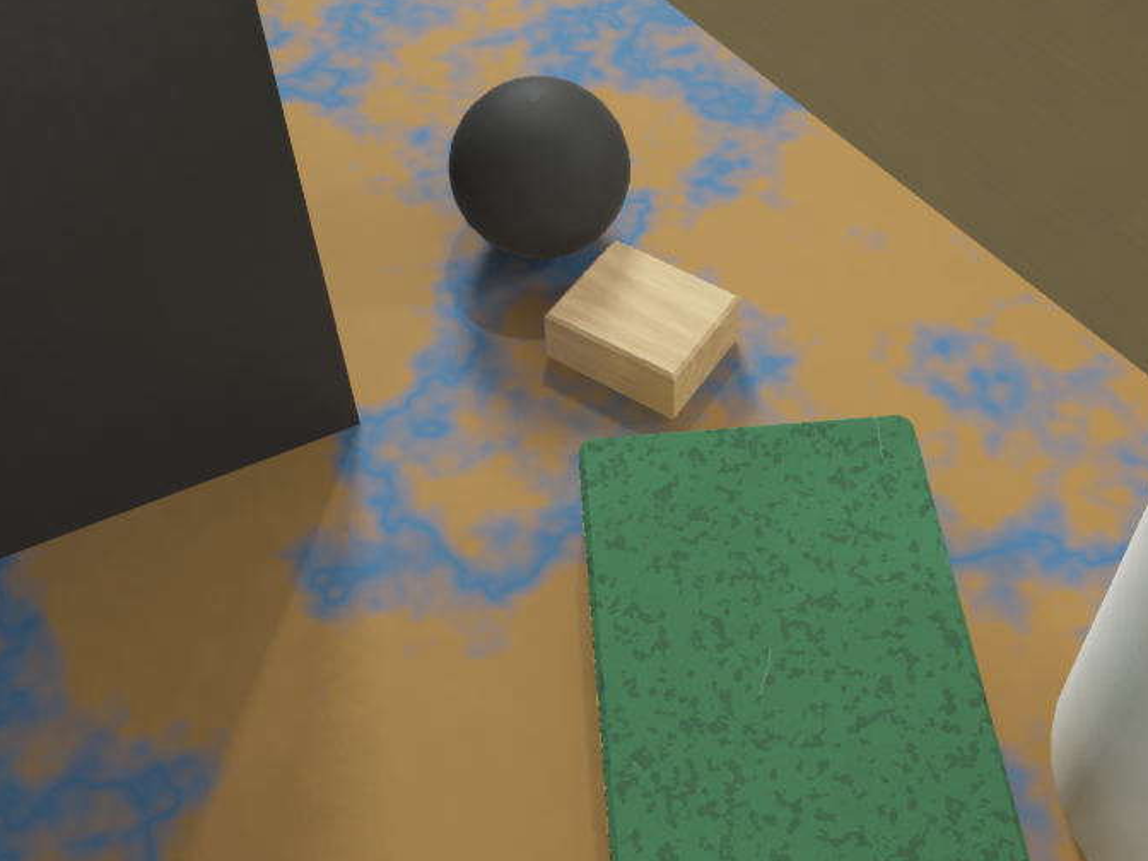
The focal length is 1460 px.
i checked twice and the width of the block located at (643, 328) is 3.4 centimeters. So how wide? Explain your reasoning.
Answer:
True size ≈ 3.4 cm (your figure)
No estimate is needed, so the answer is 3.4 cm.
